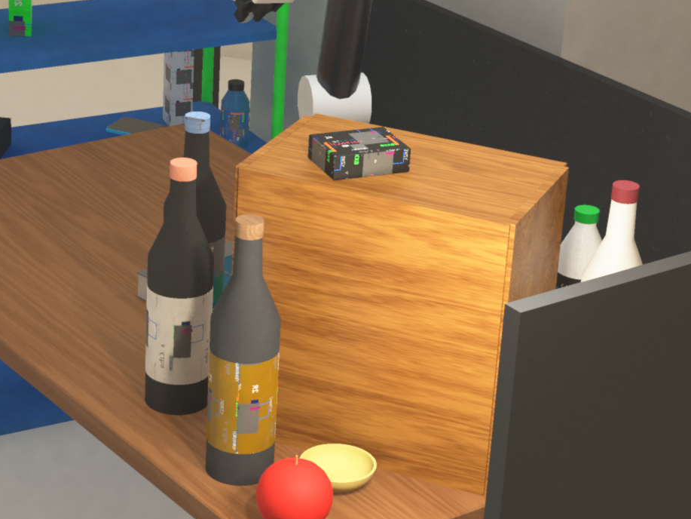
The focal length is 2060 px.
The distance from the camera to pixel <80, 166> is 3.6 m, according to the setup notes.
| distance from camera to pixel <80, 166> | 3.6 m |
